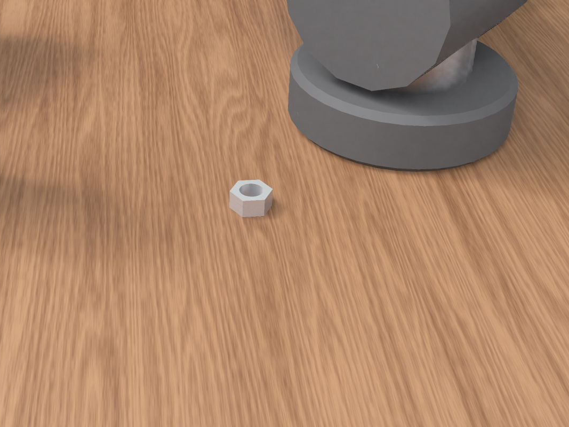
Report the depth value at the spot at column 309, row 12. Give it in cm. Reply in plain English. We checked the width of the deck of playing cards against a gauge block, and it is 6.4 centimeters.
That's 54.7 centimeters.
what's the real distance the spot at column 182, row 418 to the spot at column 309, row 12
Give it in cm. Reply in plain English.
Roughly 24.7 centimeters in a straight line.
